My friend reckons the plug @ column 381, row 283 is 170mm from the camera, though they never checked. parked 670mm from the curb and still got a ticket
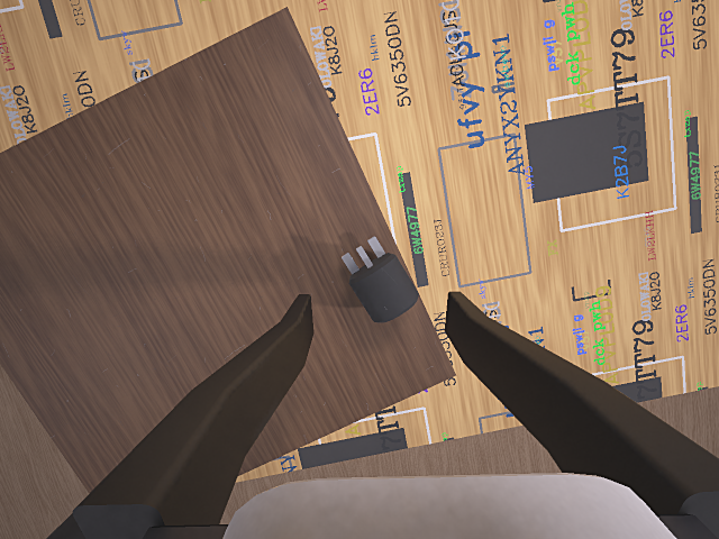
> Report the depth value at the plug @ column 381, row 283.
162mm
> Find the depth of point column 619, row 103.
197mm
